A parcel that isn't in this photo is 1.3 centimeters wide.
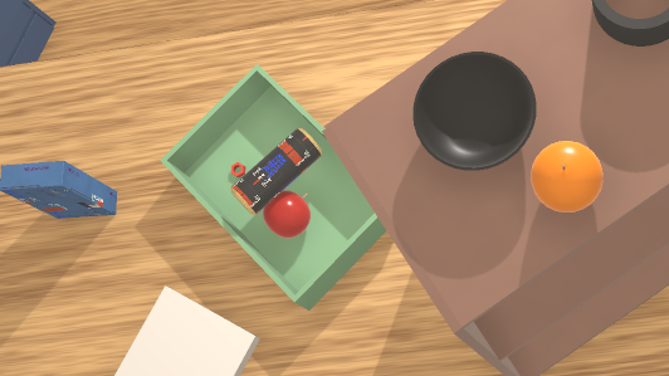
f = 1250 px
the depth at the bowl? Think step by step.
Real size ≈ 12.0 cm
Edge pixels: (431, 154), (517, 68)
Size in the image = √((517 − 431)² + (154 − 68)²) = 122 px
Distance from the camera = focal length × real size ÷ size in the image = 1250 × 12.0 ÷ 122 = 123.0 cm
